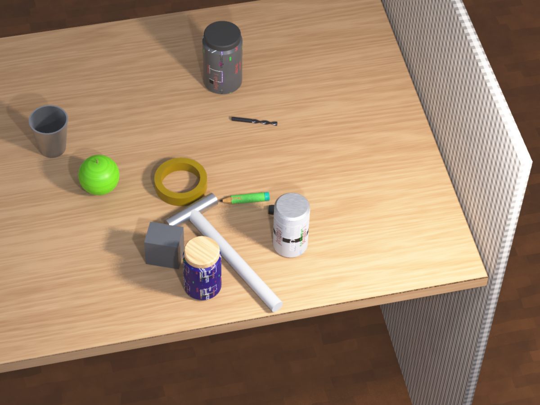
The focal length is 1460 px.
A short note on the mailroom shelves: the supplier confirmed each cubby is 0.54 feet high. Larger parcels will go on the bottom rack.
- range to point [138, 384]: 11.8 feet
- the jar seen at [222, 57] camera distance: 9.6 feet
